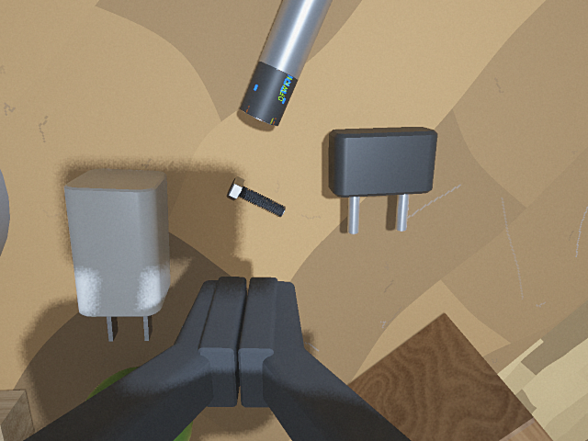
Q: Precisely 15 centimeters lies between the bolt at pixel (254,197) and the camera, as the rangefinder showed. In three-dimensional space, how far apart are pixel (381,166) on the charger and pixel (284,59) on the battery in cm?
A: Around 4.8 centimeters.
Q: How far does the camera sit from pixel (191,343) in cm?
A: Around 8.2 centimeters.
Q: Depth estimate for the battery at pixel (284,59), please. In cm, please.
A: Around 12.7 centimeters.
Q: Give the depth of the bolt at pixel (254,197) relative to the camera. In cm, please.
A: 15 centimeters.
